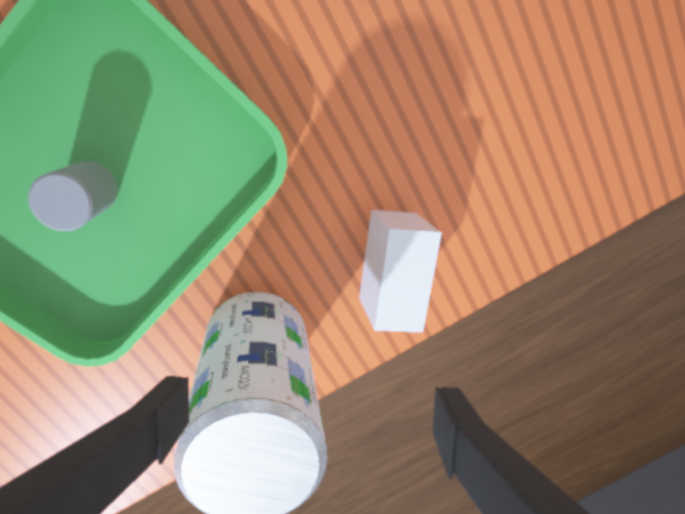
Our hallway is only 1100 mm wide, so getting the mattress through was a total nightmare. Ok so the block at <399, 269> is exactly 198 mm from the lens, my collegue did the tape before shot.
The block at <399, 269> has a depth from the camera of 198 mm.
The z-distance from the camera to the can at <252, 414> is 143 mm.
